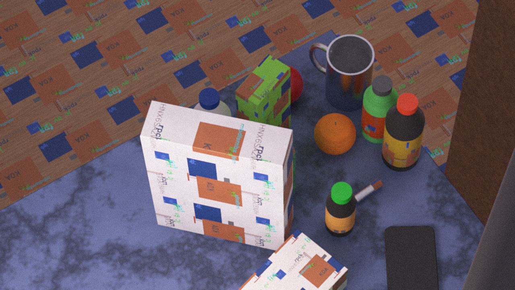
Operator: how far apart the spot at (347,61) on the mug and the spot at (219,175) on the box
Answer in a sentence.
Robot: A string stretched from the spot at (347,61) on the mug to the spot at (219,175) on the box would measure 0.39 metres.
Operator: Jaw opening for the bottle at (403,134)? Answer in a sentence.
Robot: Edge to edge, the bottle at (403,134) spans 0.06 metres.
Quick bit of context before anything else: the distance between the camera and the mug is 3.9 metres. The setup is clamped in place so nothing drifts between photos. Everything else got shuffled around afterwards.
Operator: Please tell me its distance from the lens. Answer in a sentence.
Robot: The distance from the camera to the mug is 3.9 metres.
